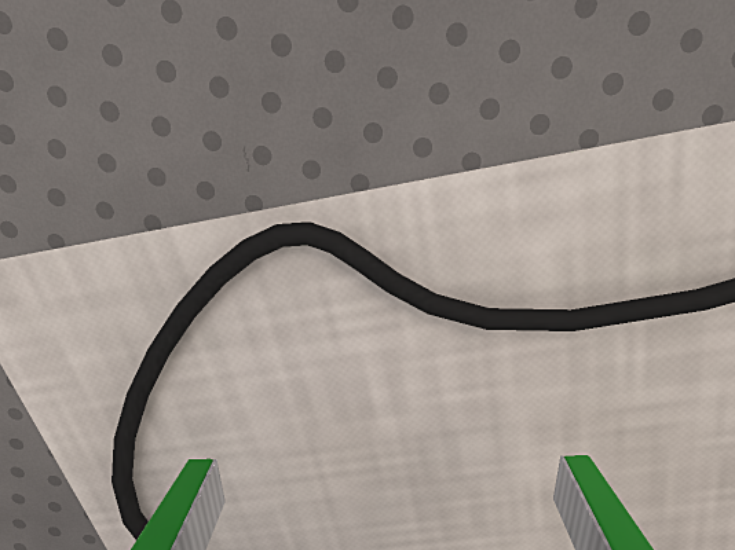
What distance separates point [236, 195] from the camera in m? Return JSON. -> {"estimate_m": 0.118}
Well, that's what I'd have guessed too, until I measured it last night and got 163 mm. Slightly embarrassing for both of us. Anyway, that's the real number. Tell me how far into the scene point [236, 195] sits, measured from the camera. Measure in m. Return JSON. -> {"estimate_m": 0.163}
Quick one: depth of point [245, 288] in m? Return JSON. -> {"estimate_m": 0.174}
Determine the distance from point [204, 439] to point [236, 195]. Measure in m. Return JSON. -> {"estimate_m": 0.111}
